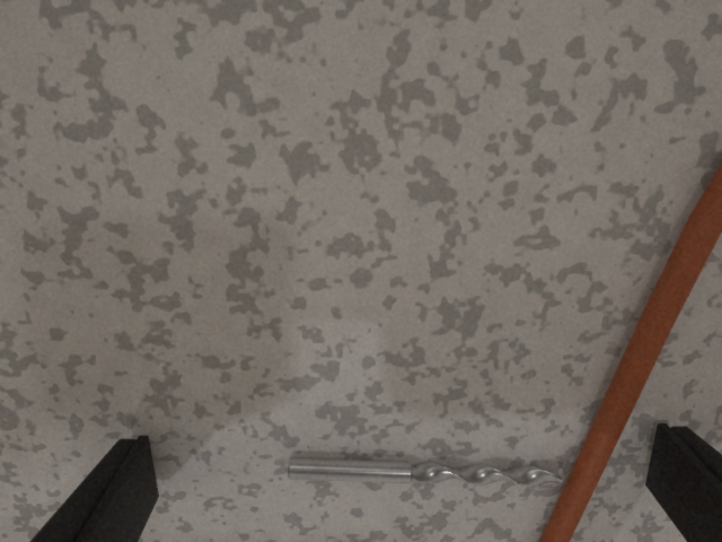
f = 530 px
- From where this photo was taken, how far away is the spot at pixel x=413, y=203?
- 3.9in
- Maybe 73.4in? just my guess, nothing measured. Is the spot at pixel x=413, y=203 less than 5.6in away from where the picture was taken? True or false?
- True
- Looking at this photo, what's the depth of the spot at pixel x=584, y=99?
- 3.6in
